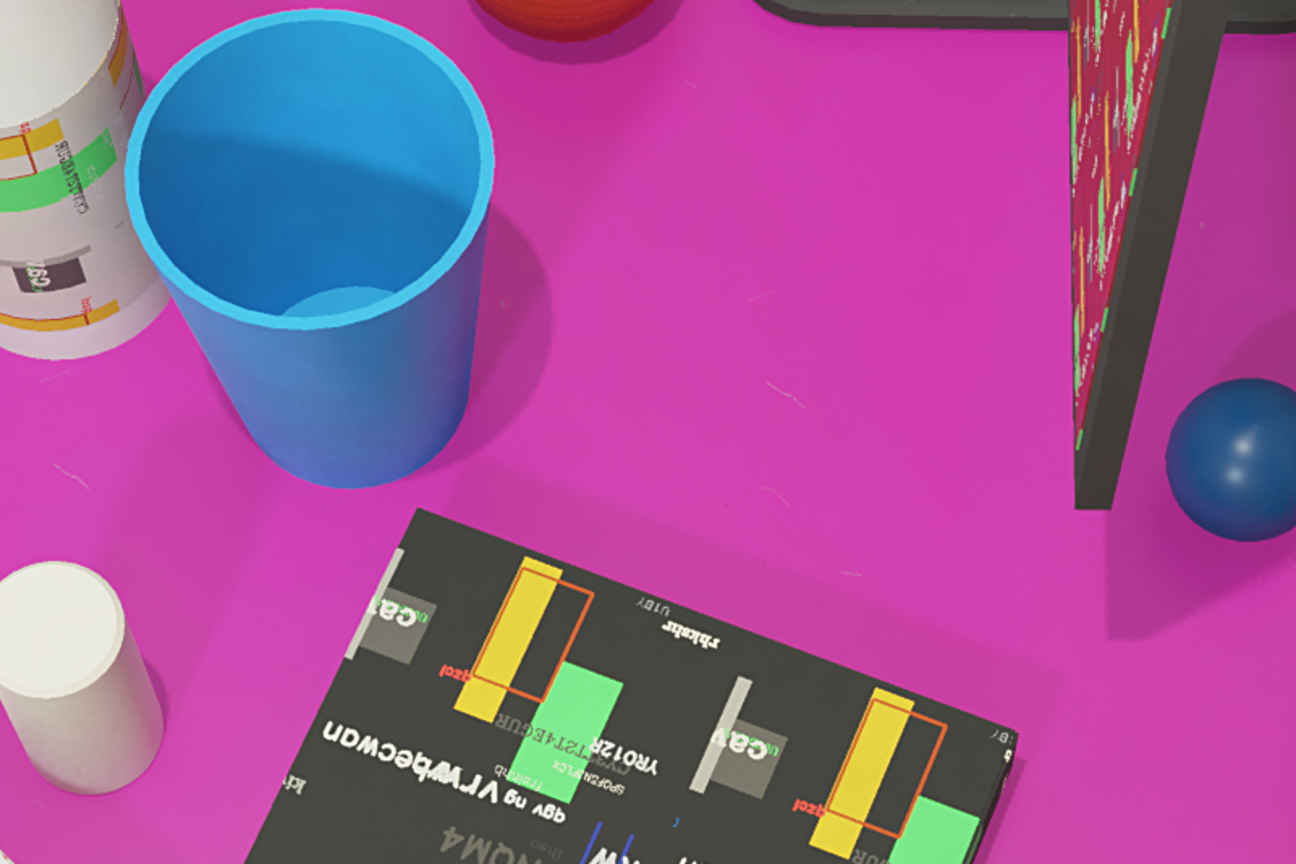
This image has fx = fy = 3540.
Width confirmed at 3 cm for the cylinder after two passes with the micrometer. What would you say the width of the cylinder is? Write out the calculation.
Actual size = 3.0 cm (given)
Answer: 3.0 cm
